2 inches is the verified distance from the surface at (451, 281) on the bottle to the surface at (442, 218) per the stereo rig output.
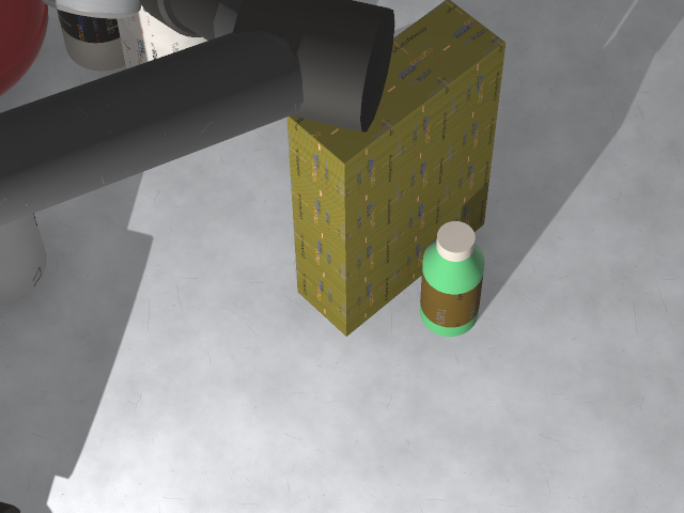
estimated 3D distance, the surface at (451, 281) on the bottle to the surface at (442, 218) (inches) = 2
